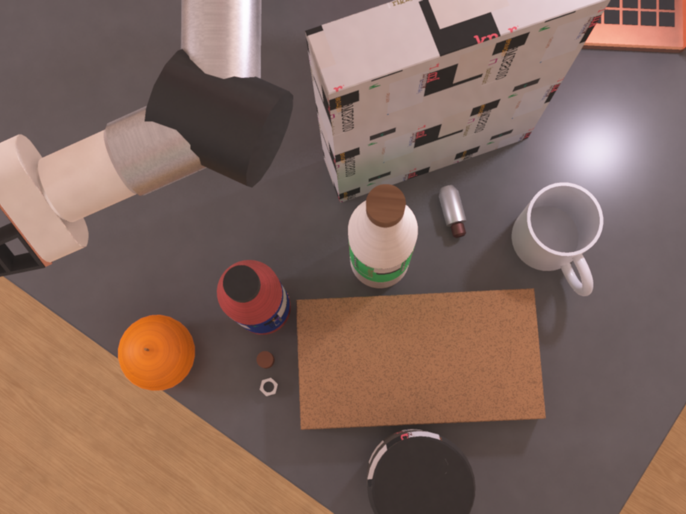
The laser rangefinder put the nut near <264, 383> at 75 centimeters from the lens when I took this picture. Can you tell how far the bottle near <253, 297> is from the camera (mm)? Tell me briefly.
That's 635mm.

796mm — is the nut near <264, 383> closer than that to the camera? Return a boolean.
True

